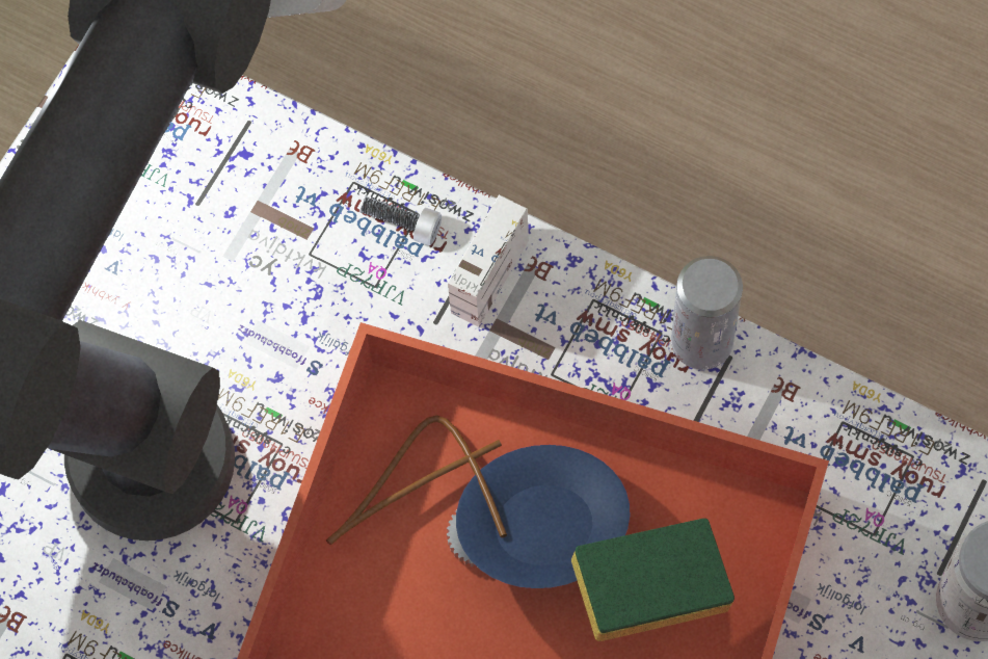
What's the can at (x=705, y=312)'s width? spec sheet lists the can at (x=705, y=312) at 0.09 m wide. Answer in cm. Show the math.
True span = 9.0 cm (as stated)
So the width is 9.0 cm.
